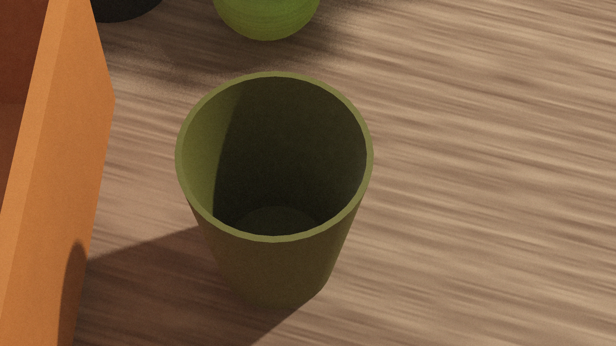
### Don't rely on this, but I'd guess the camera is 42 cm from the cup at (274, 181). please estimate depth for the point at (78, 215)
50.9 cm

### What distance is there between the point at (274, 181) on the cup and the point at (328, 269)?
5.9 cm

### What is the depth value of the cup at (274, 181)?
53 cm

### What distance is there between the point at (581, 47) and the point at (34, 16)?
31.3 cm

